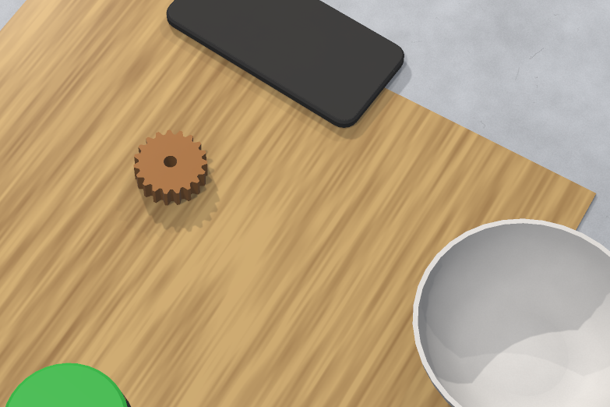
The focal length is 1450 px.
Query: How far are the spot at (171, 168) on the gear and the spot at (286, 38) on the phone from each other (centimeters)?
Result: Around 13 cm.
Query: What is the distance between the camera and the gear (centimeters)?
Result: 92.7 cm, roughly.
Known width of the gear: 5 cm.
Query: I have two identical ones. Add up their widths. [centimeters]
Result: It works out to 10 cm.
